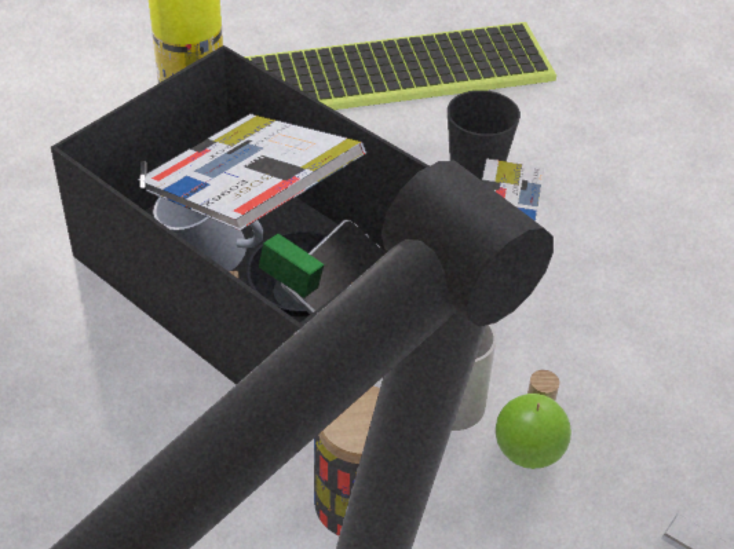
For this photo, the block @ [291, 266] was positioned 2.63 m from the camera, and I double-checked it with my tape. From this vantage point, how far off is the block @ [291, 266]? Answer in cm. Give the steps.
Depth = 263.0 cm (as stated)
So the depth is 263.0 cm.
